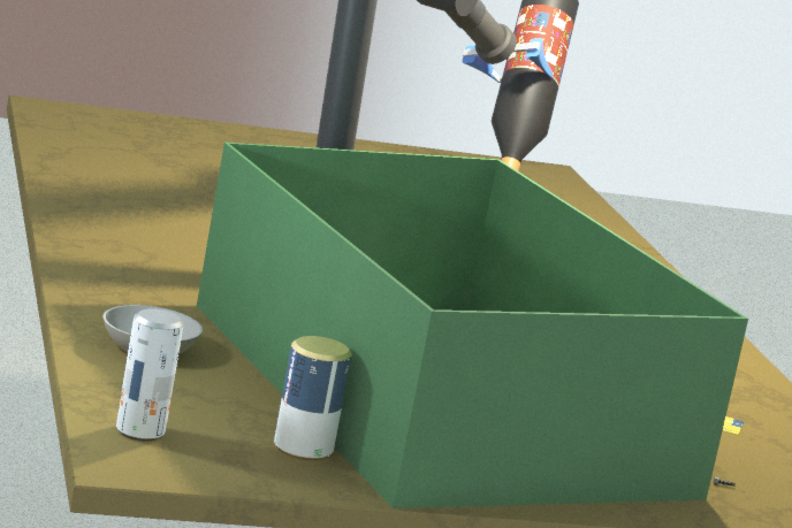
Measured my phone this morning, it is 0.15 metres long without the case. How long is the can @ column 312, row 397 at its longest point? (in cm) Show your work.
Depth: about 234.1 cm
Edge pixels: (301, 458), (323, 338)
Size in the image = sqrt((323 - 301)^2 + (458 - 338)^2) = 122 px
Focal length: about 2160 px
Real size = depth * size in the image / focal length = 234.1 * 122 / 2160 = 13.2 cm
